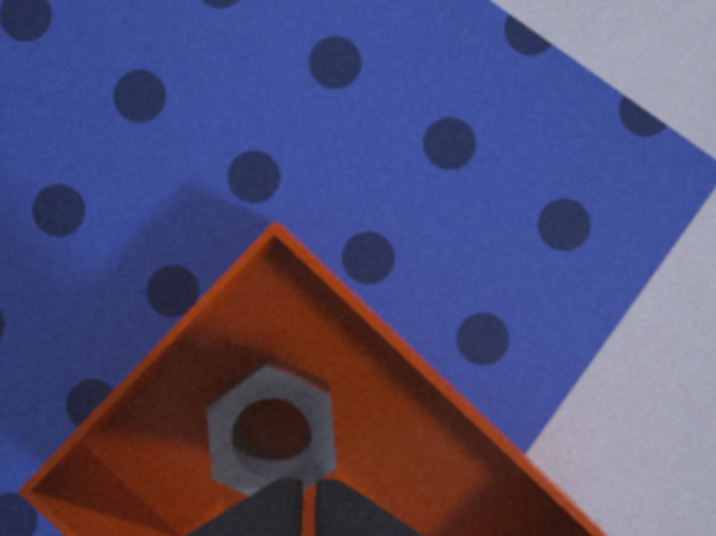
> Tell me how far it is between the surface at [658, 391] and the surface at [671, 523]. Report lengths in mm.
39
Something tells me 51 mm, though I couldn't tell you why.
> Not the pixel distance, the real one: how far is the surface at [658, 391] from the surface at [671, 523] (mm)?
39
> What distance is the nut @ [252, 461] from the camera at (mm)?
166
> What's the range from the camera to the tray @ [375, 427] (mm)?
178
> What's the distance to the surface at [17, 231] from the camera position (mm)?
172
